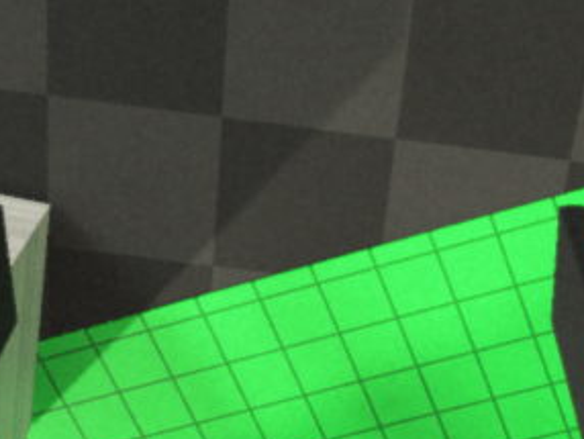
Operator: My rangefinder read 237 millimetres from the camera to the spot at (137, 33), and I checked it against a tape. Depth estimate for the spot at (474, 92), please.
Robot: 234 millimetres.
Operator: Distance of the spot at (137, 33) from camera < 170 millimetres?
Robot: No.
